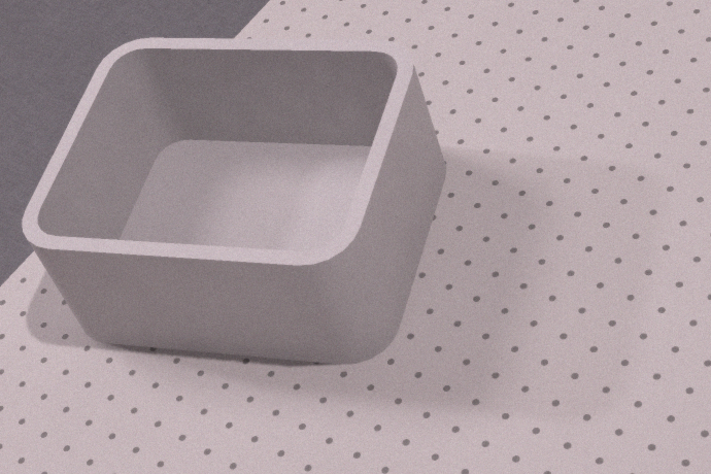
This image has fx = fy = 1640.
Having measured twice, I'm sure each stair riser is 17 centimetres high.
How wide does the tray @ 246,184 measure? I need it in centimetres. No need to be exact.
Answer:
11 centimetres
